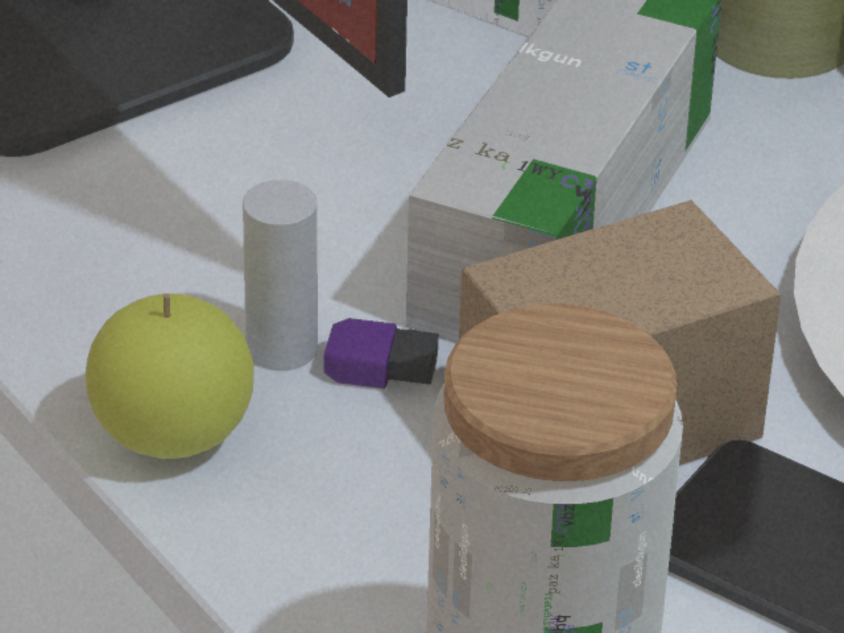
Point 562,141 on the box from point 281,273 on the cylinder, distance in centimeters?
13.2 centimetres

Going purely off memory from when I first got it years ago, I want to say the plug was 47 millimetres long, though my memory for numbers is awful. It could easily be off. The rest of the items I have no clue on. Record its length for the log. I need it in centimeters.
4.4 centimetres

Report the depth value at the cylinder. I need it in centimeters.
114.7 centimetres

